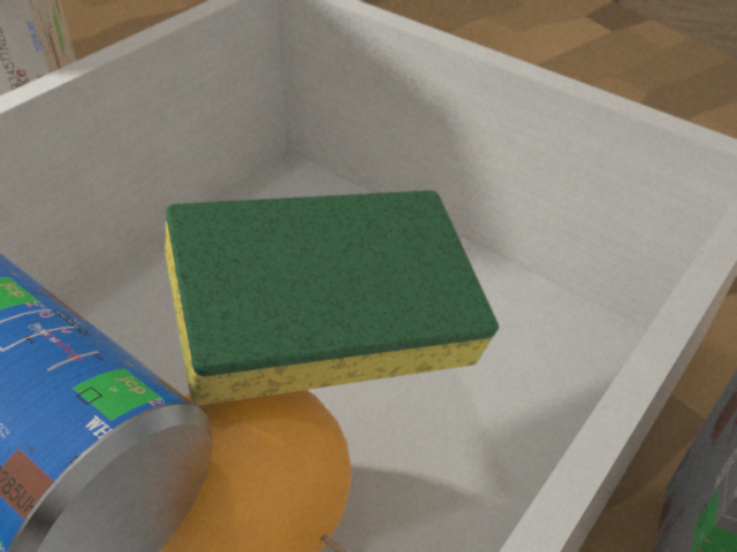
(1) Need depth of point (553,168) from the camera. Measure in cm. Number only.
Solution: 38.4
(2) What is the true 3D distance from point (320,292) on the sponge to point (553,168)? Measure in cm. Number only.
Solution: 17
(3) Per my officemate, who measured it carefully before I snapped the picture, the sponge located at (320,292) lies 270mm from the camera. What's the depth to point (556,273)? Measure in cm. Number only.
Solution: 42.1
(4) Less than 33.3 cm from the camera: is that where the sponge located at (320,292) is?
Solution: yes
